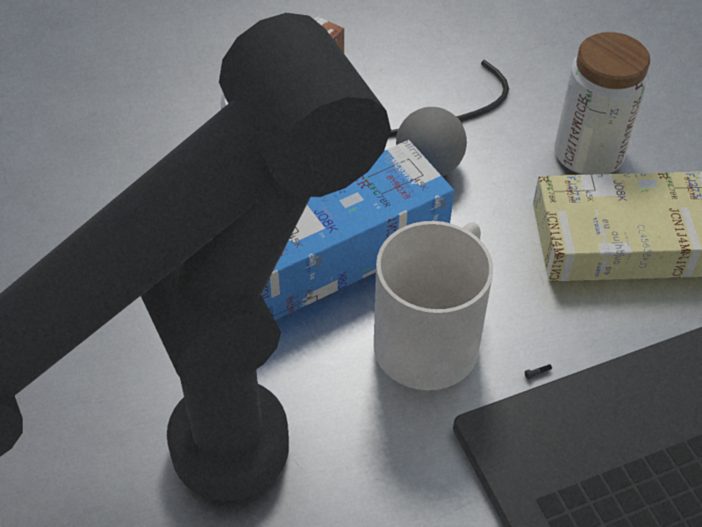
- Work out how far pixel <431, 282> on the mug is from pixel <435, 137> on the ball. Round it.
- ~15 cm
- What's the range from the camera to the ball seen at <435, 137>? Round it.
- The camera is 96 cm from the ball seen at <435, 137>.
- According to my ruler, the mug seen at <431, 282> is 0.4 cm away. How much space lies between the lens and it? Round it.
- I think there's been a mix-up: it looks like 90 cm, not 0.4 cm.
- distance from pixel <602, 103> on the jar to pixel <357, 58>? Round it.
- Just about 29 cm.
